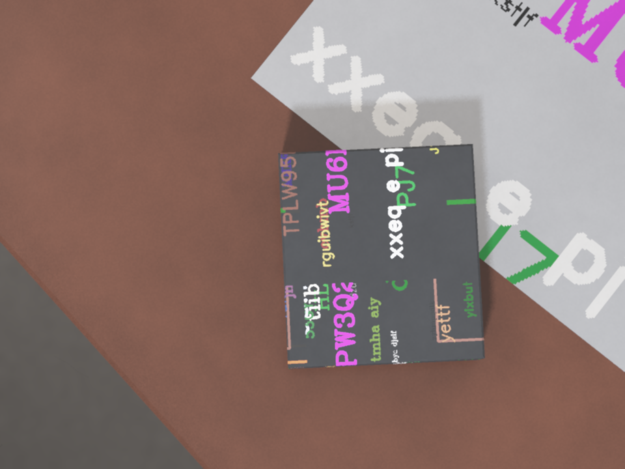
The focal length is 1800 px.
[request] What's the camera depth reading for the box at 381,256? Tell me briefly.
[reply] The distance between the lens and the box at 381,256 is 67 cm.
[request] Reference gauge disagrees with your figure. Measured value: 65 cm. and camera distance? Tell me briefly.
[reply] The camera is separated from the box at 381,256 by 65 cm.
